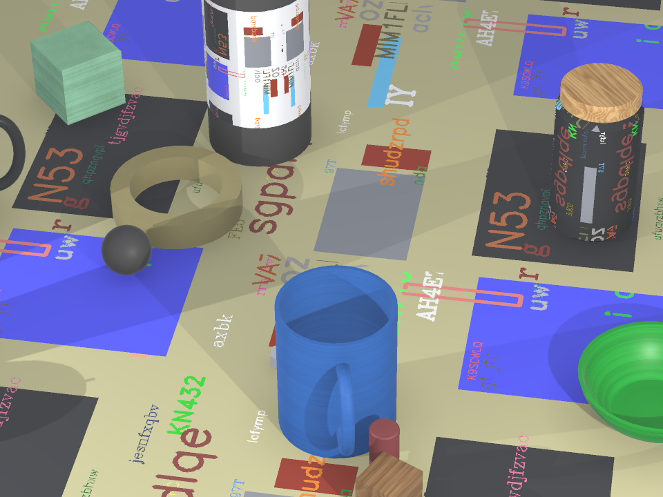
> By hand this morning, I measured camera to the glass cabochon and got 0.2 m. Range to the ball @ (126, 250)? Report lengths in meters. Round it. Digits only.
1.7
